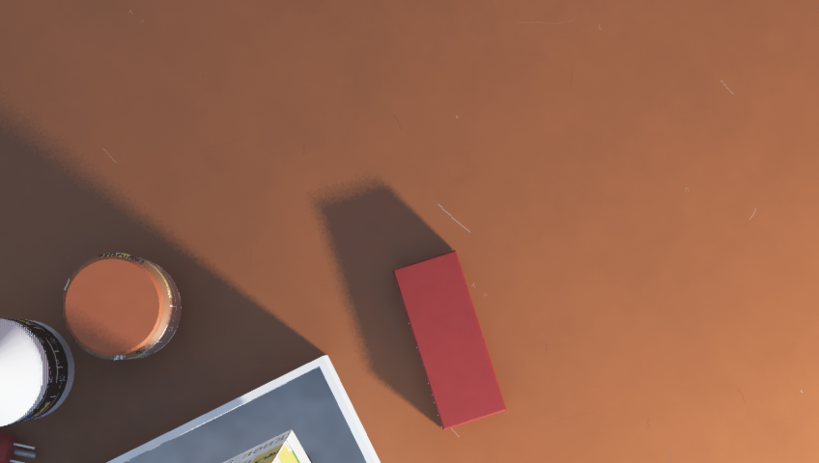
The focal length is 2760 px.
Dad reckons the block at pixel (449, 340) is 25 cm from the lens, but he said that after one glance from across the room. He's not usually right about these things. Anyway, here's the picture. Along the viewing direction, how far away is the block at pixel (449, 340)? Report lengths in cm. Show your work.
True span ≈ 4.8 cm
Endpoints: (418, 349), (480, 330)
Apparent span = sqrt((480 - 418)^2 + (349 - 330)^2) = 65 px
Depth = focal length * true span / apparent span = 2760 * 4.8 / 65 = 203.8 cm
